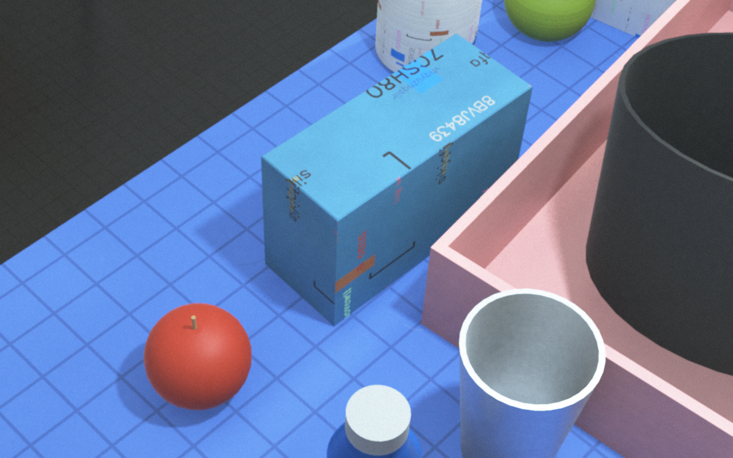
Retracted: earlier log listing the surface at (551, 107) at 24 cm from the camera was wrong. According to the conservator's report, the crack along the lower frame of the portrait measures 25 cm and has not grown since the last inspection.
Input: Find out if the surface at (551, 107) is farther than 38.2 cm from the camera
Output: Yes.
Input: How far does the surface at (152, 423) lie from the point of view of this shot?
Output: 70.2 cm, roughly.
